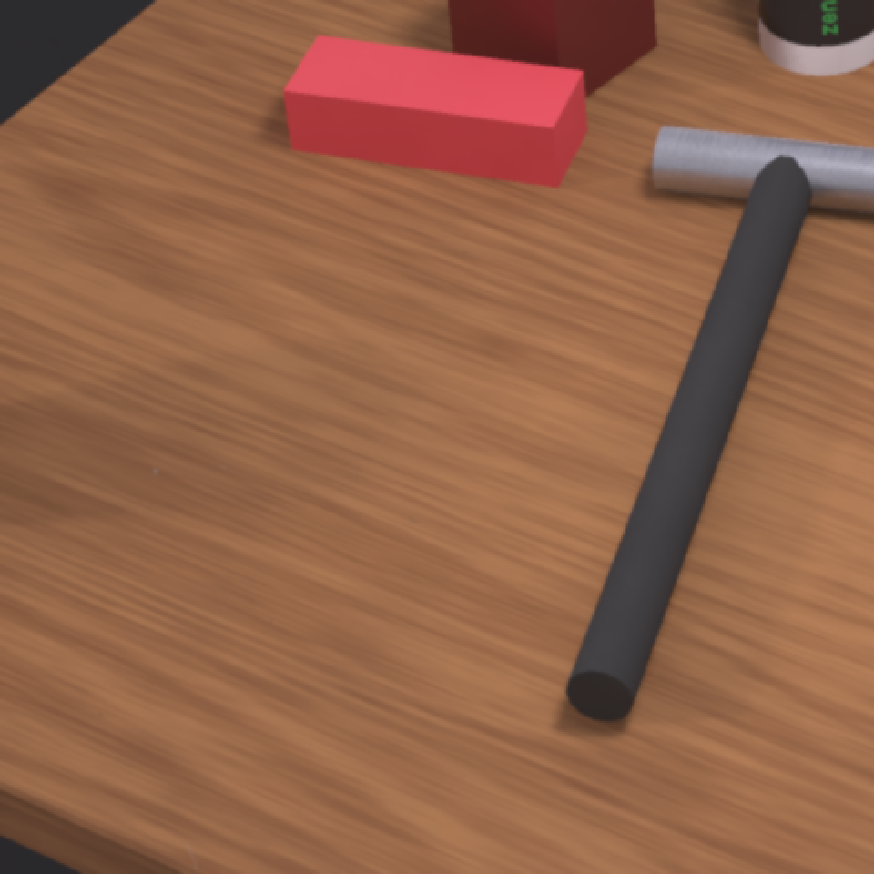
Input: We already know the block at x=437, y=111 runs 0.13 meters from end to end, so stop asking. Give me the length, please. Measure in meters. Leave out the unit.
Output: 0.13
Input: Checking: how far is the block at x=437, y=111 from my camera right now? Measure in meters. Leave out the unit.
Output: 1.69
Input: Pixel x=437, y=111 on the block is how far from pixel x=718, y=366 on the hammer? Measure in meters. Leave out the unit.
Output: 0.21
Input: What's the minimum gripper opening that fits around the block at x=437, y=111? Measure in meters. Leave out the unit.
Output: 0.05
